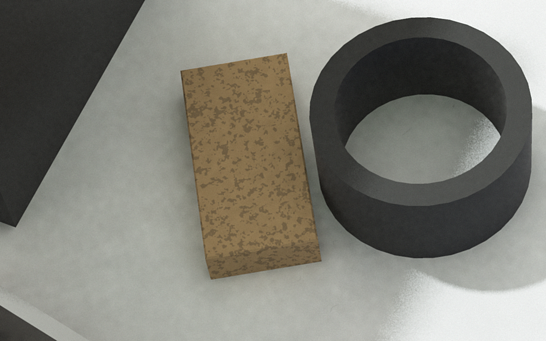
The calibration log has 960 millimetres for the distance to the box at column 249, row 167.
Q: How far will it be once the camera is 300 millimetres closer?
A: 660 millimetres
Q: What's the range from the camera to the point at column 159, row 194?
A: 983 millimetres
